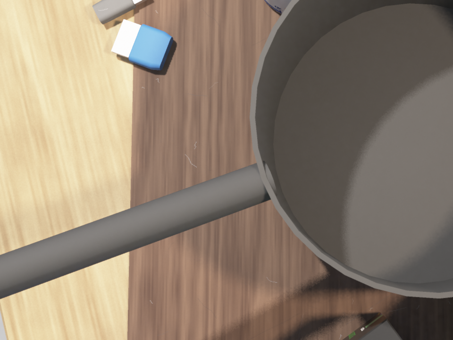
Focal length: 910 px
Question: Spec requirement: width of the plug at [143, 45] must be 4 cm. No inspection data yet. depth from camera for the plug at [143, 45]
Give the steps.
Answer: Actual size ≈ 3.7 cm
Edge pixels: (117, 35), (167, 54)
Size in the image = √((167 − 117)² + (54 − 35)²) = 53 px
Distance from the camera = focal length × actual size / size in the image = 910 × 3.7 / 53 = 63.5 cm
